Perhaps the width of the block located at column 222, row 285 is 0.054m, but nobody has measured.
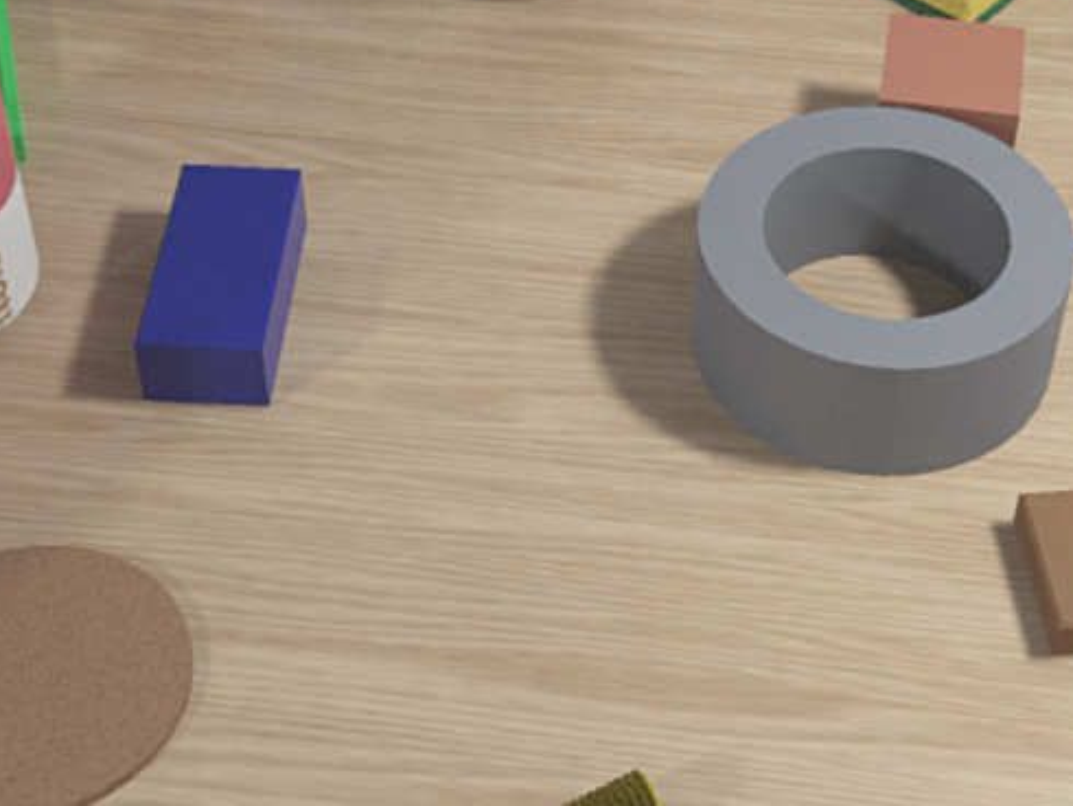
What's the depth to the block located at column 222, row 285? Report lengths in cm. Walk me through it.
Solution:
Physical size ~ 4.3 cm
Opposite edges: (153, 270), (290, 298)
Size in the image = sqrt((290 - 153)**2 + (298 - 270)**2) = 140 px
Focal length ~ 2280 px
Depth = focal length * physical size / size in the image = 2280 * 4.3 / 140 = 70.0 cm
